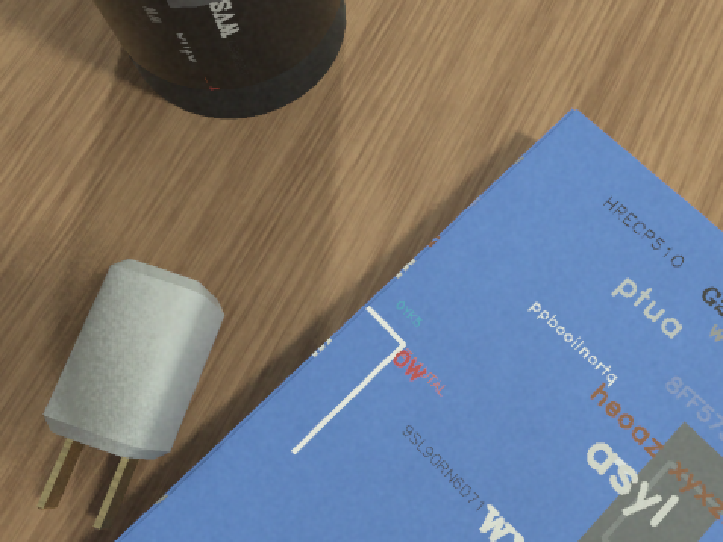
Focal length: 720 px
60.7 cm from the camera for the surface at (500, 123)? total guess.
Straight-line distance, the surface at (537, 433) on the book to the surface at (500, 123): 8.3 cm.
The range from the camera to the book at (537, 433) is 14.3 cm.
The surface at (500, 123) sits 18.7 cm from the camera.
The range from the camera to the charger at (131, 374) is 14.8 cm.
